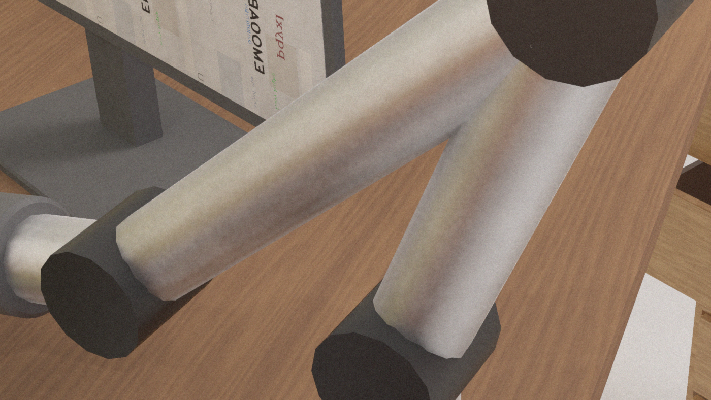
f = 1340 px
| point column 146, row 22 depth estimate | 947 millimeters |
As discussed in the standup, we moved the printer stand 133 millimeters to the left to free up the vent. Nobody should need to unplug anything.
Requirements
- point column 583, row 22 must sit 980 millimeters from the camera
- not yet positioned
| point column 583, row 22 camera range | 454 millimeters |
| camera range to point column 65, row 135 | 1086 millimeters |
